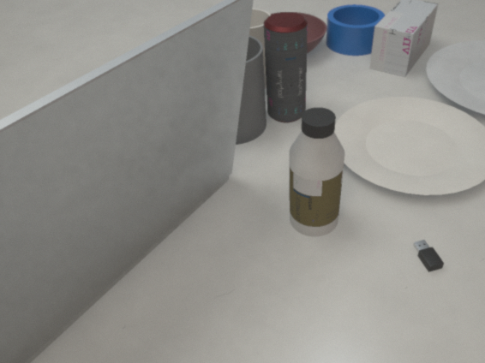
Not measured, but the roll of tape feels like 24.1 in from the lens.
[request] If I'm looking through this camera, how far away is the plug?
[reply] 17.1 in
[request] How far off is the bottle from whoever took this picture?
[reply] 16.1 in
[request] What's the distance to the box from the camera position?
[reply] 25.9 in
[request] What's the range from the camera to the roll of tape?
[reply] 28.7 in
